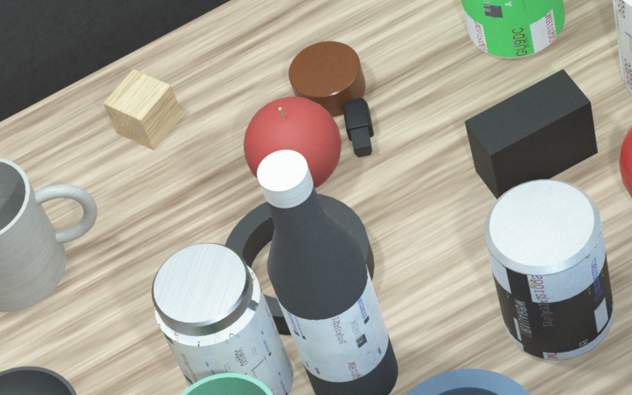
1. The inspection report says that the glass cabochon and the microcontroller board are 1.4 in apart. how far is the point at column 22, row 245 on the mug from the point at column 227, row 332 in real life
Estimated: 8.3 in.
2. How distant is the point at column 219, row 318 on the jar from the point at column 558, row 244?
approx 8.5 in
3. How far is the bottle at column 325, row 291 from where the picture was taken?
Its depth is about 47.1 in.
